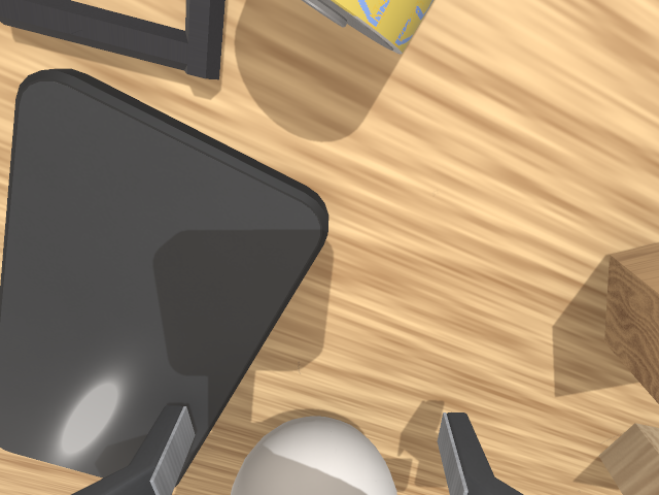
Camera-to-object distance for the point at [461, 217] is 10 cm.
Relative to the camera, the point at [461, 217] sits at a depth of 10 cm.
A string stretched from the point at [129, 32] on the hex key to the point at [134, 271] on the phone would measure 6 cm.
